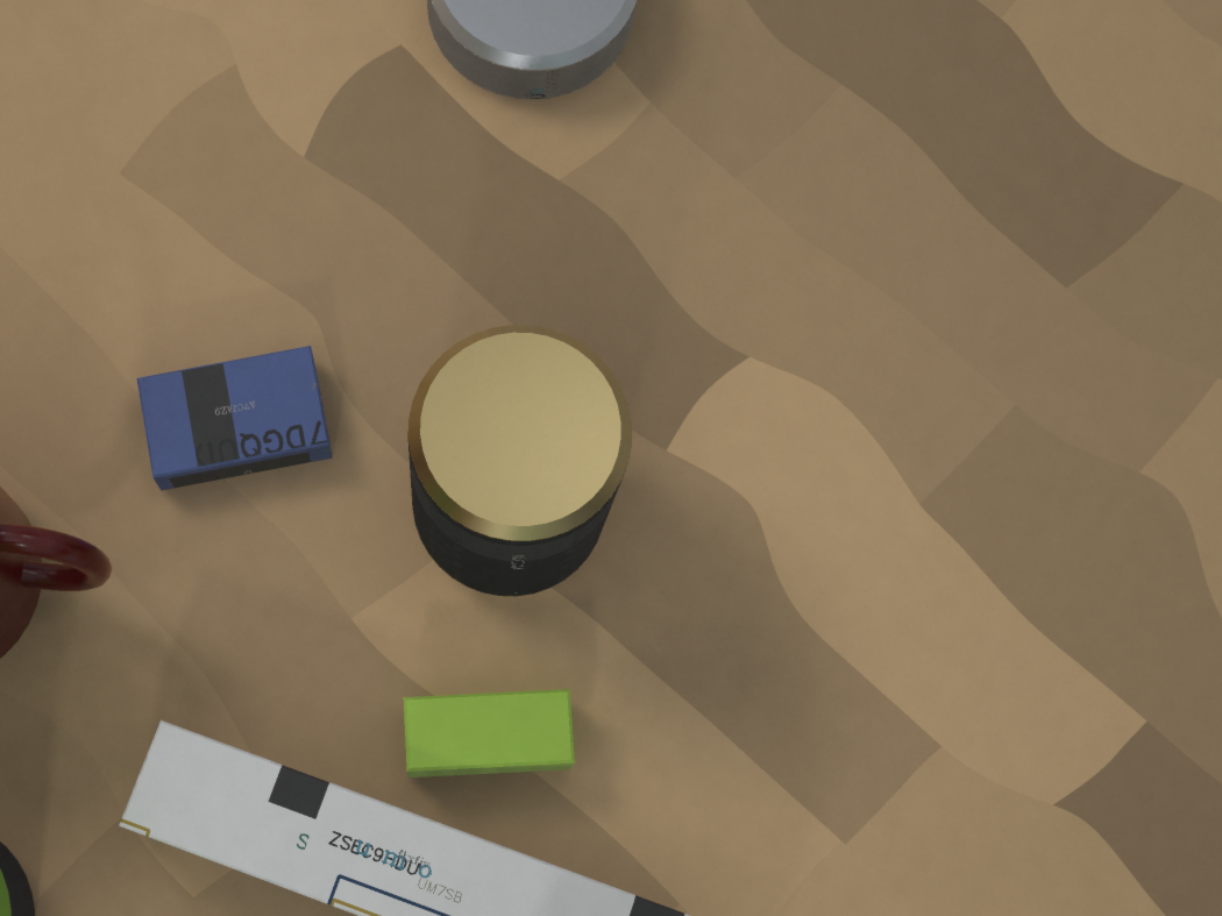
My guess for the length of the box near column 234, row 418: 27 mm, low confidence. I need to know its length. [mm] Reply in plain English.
Somewhere around 67 mm.

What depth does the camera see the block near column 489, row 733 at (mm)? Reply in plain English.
The camera is 669 mm from the block near column 489, row 733.

